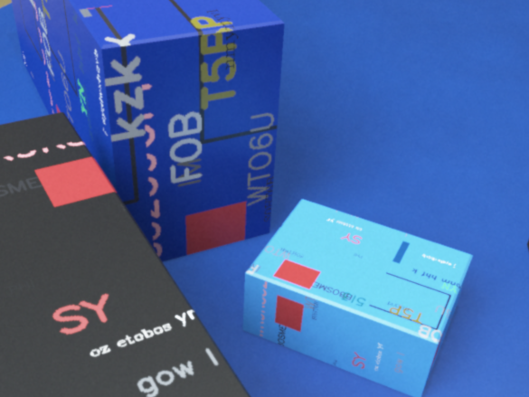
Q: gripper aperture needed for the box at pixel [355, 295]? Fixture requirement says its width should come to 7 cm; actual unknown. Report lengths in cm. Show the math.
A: Distance ≈ 22.5 cm
Edge pixels: (259, 254), (447, 327)
Apparent size = sqrt((447 - 259)^2 + (327 - 254)^2) = 202 px
Focal length ≈ 710 px
Actual size = distance * apparent size / focal length = 22.5 * 202 / 710 = 6.4 cm
